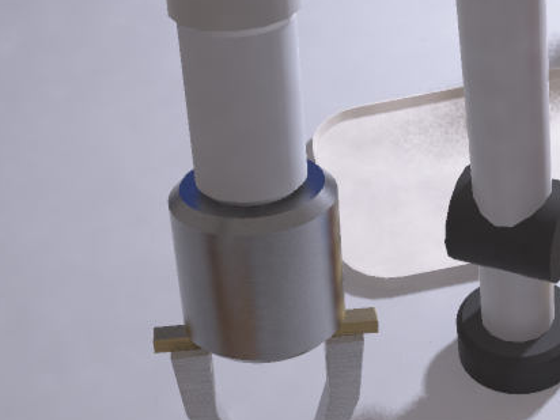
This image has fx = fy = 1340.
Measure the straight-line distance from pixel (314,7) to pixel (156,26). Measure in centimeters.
roughly 14.3 cm
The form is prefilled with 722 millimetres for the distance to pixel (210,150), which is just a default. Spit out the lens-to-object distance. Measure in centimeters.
I'd say 47.1 cm.
